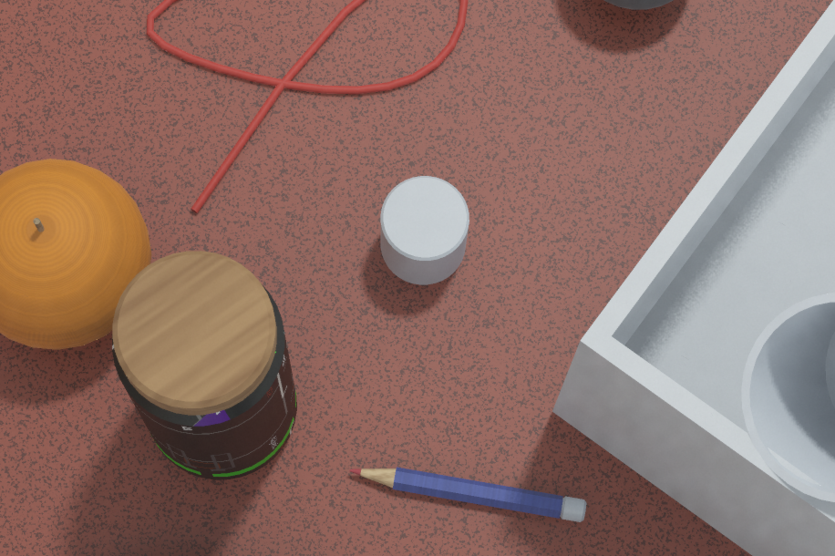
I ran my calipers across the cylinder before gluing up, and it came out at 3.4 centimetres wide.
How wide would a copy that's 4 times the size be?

13.6 centimetres.

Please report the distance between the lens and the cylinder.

About 81.4 centimetres.

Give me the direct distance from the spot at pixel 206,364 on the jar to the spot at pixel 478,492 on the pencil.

About 16.1 centimetres.

